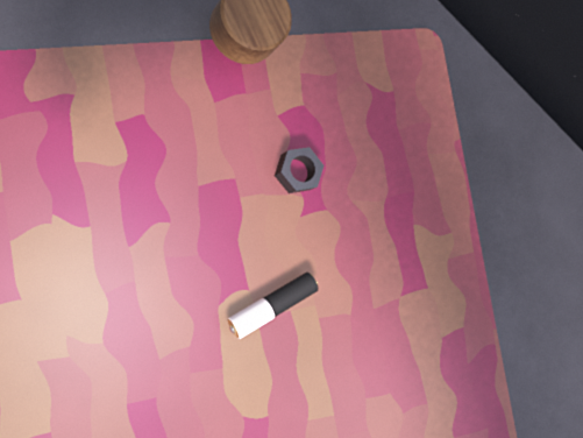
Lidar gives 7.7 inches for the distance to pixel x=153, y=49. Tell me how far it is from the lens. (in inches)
7.7 inches
